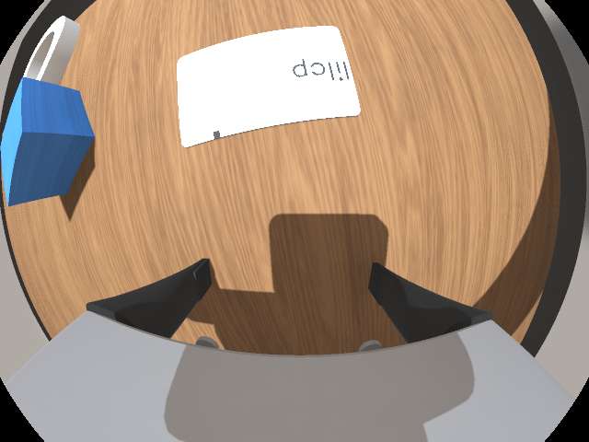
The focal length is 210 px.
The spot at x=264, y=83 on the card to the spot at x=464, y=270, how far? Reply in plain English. Straight-line distance, the spot at x=264, y=83 on the card to the spot at x=464, y=270: 0.159 metres.
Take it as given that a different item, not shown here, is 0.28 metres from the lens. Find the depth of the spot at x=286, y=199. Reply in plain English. The z-distance from the camera to the spot at x=286, y=199 is 0.093 metres.
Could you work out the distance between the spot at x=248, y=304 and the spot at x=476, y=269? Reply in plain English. Taking depth into account, the spot at x=248, y=304 and the spot at x=476, y=269 are 0.151 metres apart.
